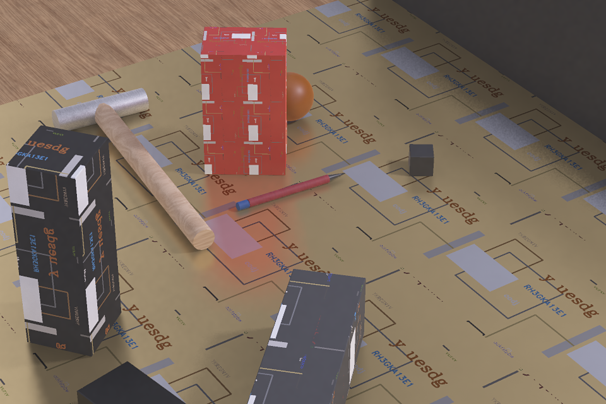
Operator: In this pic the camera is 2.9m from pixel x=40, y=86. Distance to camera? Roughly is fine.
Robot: 2.9m
